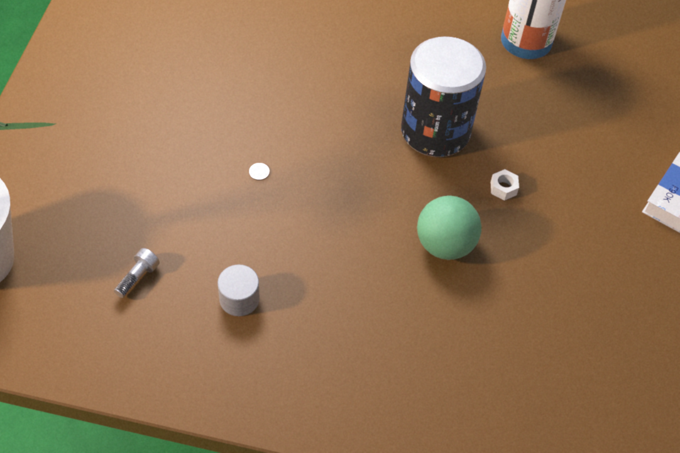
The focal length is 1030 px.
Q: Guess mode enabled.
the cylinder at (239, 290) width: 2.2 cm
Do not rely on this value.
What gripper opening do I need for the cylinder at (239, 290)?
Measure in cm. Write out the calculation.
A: Depth ≈ 94.0 cm
Endpoints: (218, 291), (258, 289)
Span in pixels = sqrt((258 - 218)^2 + (291 - 289)^2) = 40 px
True span = depth * span in pixels / focal length = 94.0 * 40 / 1030 = 3.7 cm
